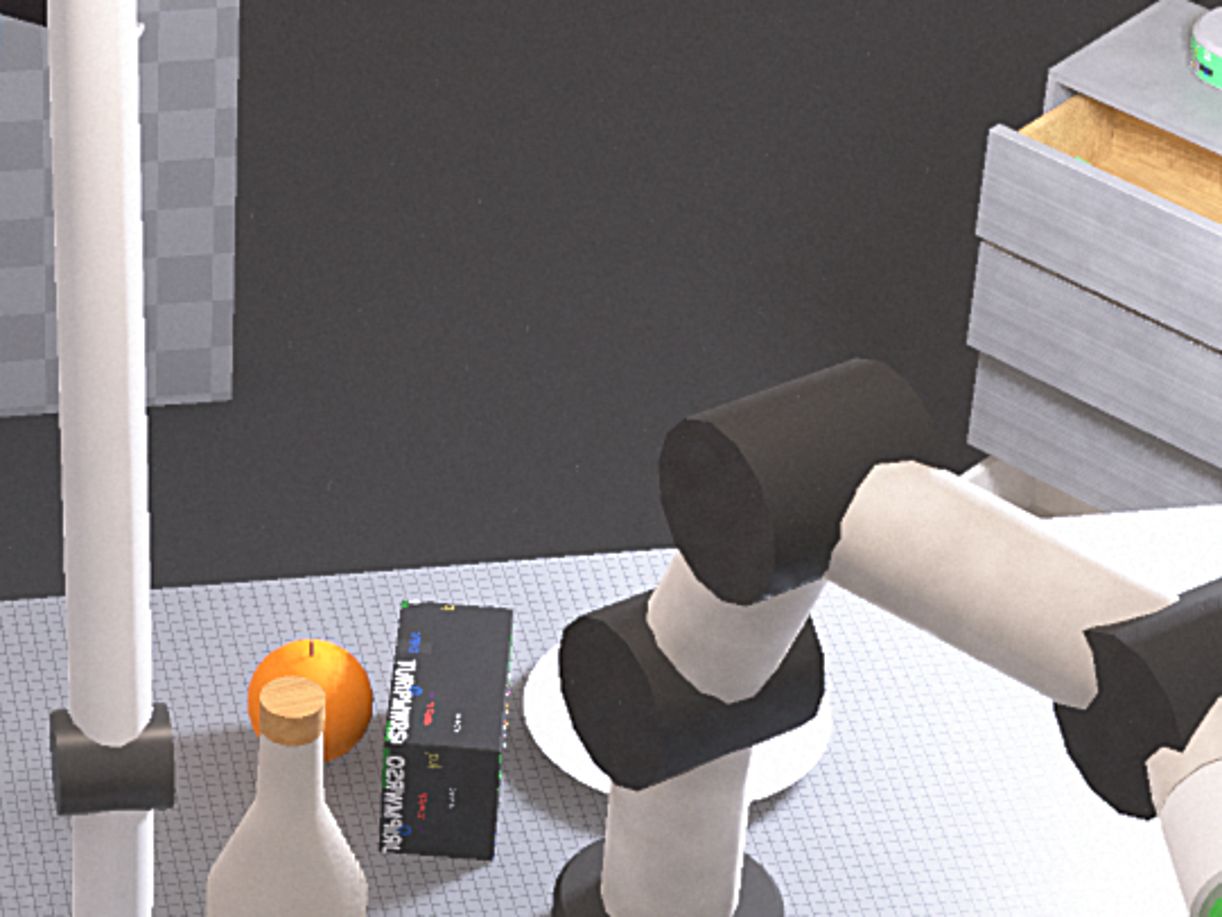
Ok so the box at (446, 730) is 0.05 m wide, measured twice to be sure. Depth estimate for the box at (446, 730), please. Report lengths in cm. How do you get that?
Real size ≈ 5.0 cm (from the question)
Edges: (387, 725), (504, 735)
Apparent size = sqrt((504 - 387)^2 + (735 - 725)^2) = 117 px
Focal length ≈ 4570 px
Depth = focal length * real size / apparent size = 4570 * 5.0 / 117 = 195.3 cm
